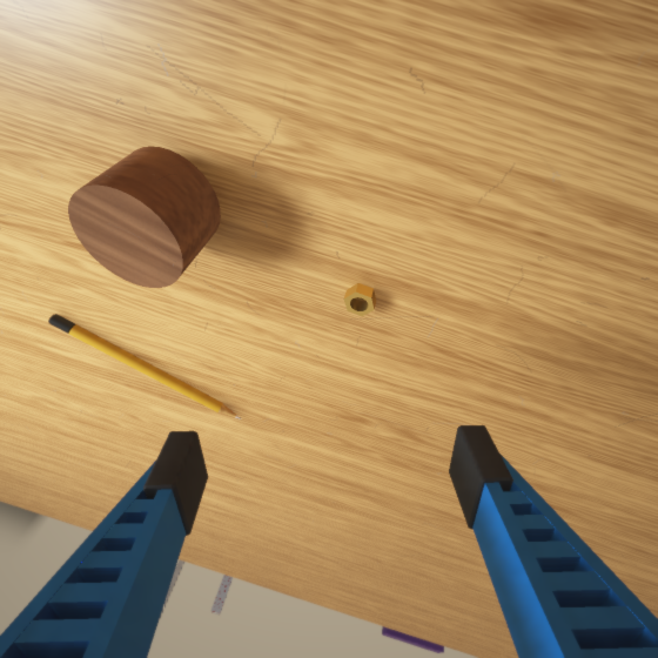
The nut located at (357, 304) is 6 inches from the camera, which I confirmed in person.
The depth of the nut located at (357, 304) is 6 inches.
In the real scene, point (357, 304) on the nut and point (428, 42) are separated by 3 inches, point to point.
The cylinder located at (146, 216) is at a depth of 4 inches.
